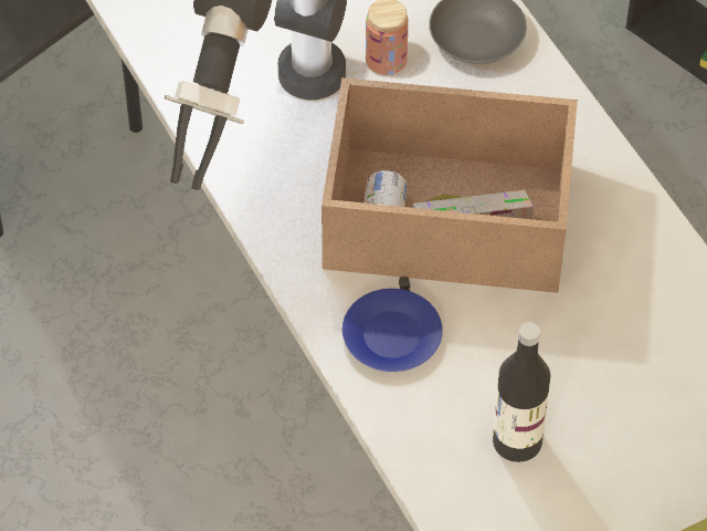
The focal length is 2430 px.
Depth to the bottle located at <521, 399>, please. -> It's about 3.56 m away.
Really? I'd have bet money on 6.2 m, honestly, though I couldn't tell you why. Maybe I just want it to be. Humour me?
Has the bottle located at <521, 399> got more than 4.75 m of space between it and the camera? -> No
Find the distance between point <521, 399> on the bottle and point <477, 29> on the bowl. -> 0.88 m or so.
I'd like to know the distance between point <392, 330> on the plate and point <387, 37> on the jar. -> I get 0.53 m.
